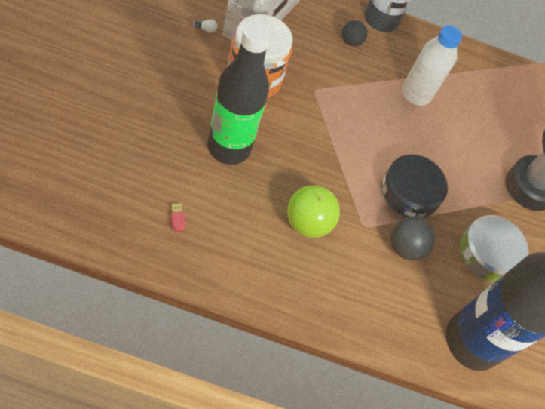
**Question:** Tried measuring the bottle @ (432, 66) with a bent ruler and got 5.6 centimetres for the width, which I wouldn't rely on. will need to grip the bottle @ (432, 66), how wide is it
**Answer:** 4.7 centimetres.

